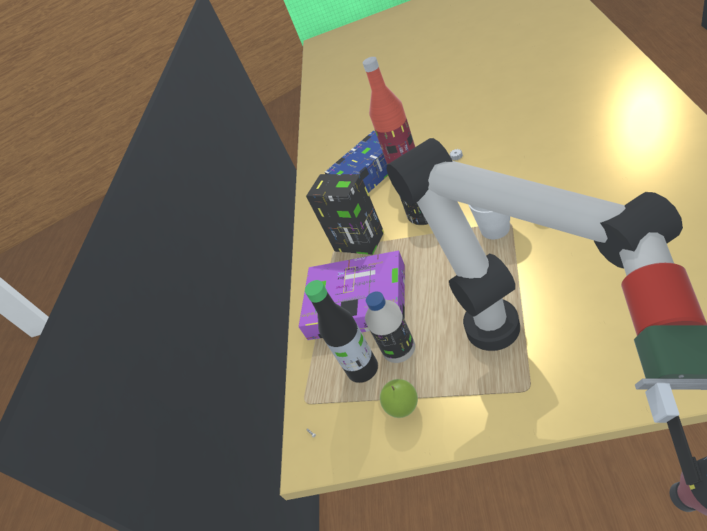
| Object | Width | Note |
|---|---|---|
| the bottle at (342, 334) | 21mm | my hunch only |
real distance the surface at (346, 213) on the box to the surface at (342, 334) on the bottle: 314mm
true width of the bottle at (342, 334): 56mm
